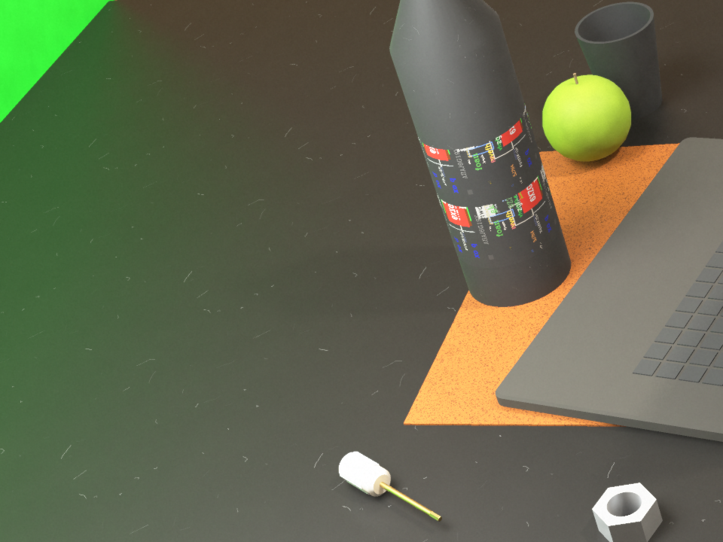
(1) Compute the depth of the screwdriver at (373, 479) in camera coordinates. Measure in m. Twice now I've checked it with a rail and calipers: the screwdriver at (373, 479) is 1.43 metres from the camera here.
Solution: Based on your figure, 1.43 metres.
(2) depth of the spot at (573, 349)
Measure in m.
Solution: 1.5 metres from the camera.
